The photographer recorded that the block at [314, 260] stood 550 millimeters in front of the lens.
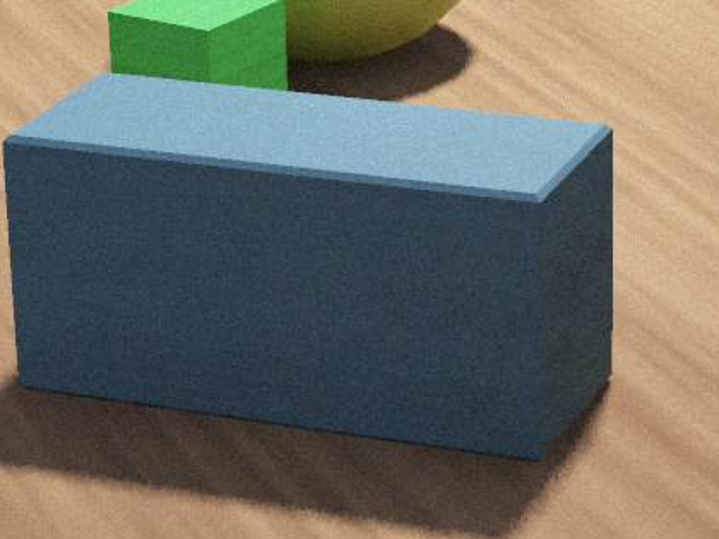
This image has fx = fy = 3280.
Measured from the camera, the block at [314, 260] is 550 millimeters away.
